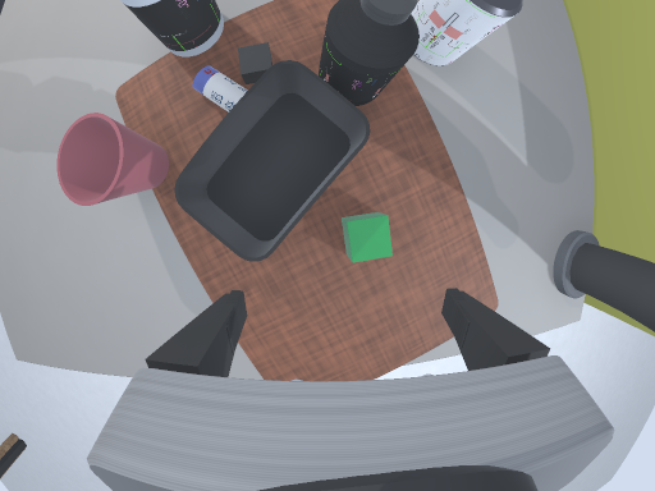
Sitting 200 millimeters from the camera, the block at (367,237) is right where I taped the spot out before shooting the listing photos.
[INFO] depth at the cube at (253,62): 178 millimeters
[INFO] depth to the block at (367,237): 200 millimeters
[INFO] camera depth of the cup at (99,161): 162 millimeters
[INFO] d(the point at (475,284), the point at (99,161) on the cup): 308 millimeters
